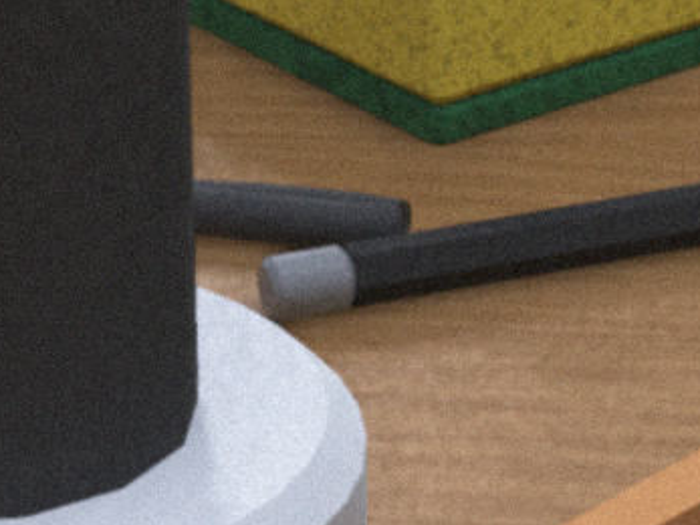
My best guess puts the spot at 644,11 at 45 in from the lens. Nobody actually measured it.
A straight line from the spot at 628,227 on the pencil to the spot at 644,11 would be 2.5 in long.
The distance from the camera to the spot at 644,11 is 24.8 in.
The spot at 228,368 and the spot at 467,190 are 5.2 in apart.
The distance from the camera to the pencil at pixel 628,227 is 22.7 in.
